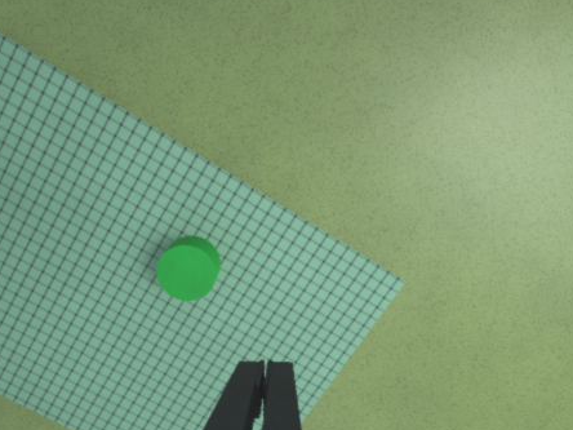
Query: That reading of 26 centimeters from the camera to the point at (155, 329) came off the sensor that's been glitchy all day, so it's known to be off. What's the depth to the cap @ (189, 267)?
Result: 29.5 centimeters
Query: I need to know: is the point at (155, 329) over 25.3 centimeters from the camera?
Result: yes
